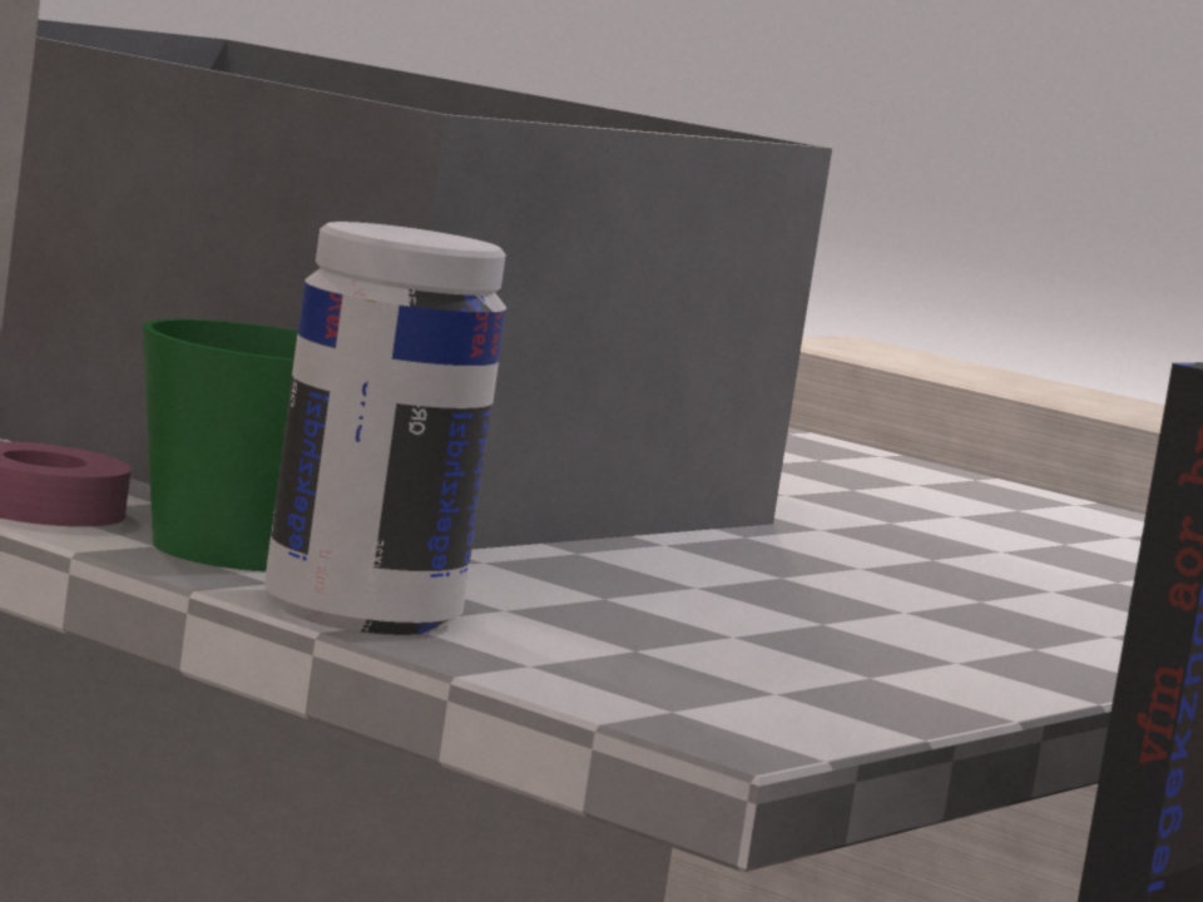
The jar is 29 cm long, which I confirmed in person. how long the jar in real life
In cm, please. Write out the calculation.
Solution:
Physical span = 29.0 cm (as stated)
There's nothing to calculate: the length is 29.0 cm.
